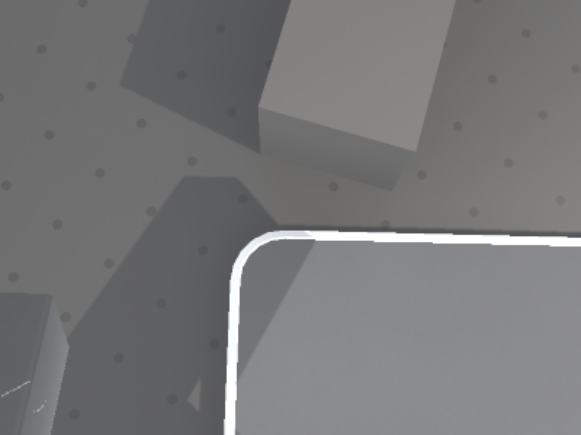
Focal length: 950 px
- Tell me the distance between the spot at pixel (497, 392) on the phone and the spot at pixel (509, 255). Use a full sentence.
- The vector from the spot at pixel (497, 392) on the phone to the spot at pixel (509, 255) has a length of 27 millimetres.
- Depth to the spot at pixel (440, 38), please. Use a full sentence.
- The spot at pixel (440, 38) has a depth from the camera of 170 millimetres.
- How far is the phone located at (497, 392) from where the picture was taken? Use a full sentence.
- In camera coordinates, the phone located at (497, 392) has a depth of 185 millimetres.
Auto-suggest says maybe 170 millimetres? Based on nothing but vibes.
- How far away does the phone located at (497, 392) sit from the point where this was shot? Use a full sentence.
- The phone located at (497, 392) is at a depth of 185 millimetres.
